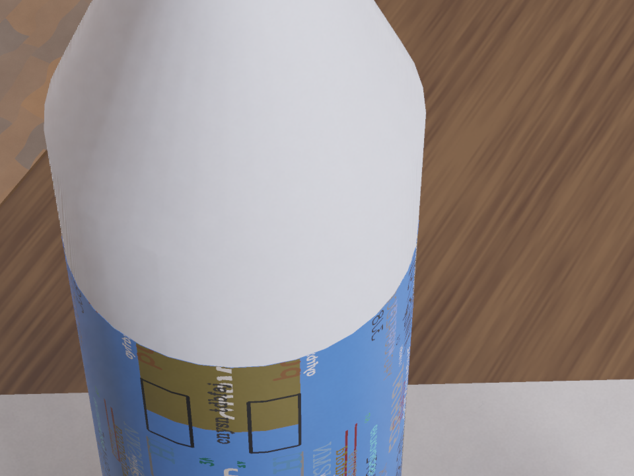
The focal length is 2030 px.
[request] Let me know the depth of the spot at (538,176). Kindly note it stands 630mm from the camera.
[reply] 630mm
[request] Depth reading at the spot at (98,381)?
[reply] ~447mm
